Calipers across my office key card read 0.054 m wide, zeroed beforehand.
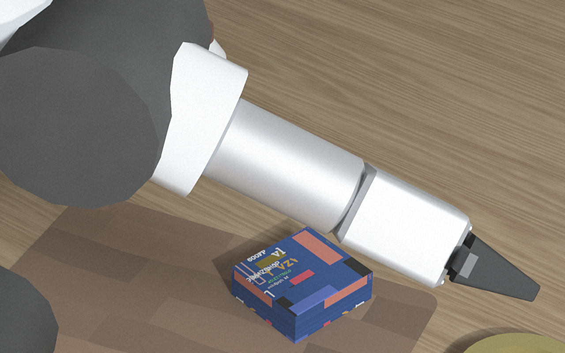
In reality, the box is 0.086 m wide.
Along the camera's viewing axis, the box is 1.158 m out.
